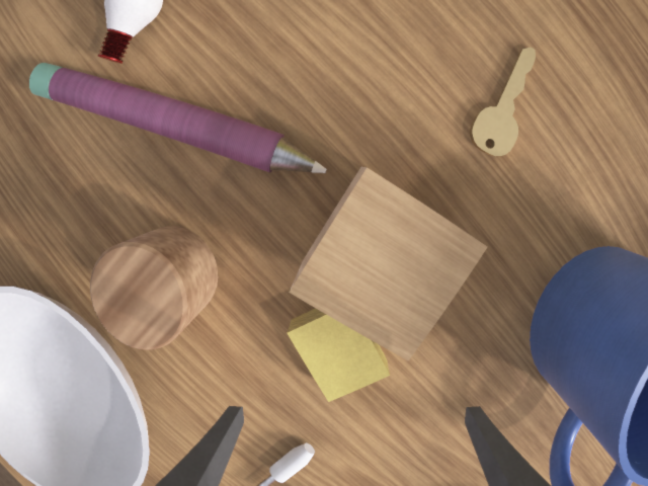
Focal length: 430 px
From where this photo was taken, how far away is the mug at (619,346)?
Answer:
11.1 centimetres
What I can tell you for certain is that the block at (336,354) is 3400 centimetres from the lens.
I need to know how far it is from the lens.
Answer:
I think there's been a mix-up: it looks like 16.5 centimetres, not 3400 centimetres.
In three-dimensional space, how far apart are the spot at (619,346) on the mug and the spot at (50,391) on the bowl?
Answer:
25.9 centimetres
